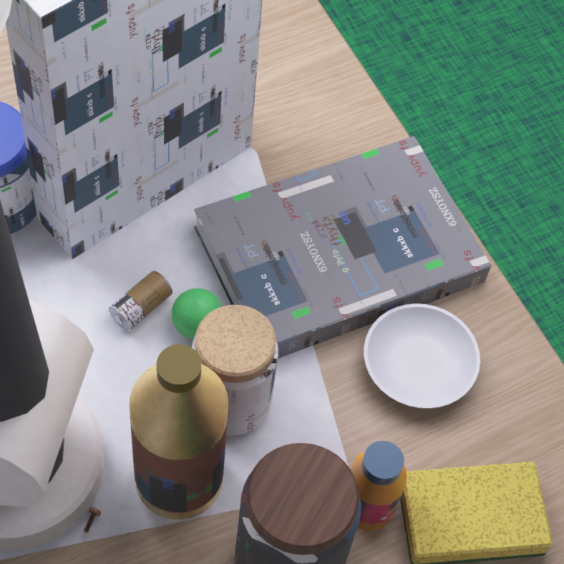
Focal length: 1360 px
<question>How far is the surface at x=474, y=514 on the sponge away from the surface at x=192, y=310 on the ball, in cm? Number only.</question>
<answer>27.6</answer>
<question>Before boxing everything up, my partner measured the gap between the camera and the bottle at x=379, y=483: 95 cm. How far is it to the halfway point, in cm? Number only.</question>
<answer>47.5</answer>
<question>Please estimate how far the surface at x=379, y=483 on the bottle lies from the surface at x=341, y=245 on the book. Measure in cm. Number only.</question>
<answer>23.3</answer>
